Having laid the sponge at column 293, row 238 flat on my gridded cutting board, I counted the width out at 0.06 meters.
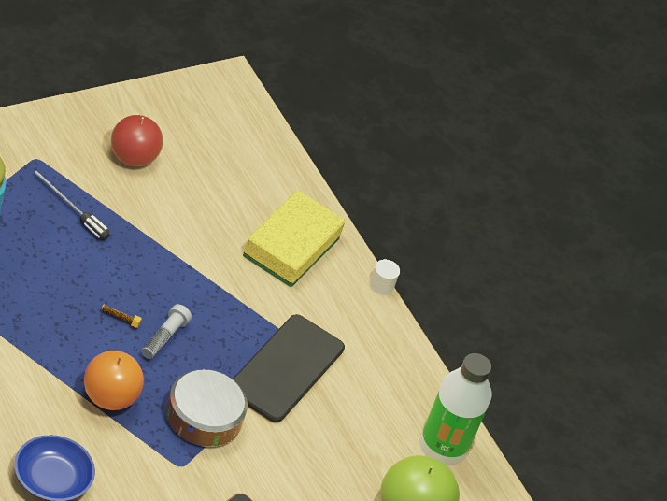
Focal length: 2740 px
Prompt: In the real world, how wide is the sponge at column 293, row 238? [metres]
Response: 0.06 meters

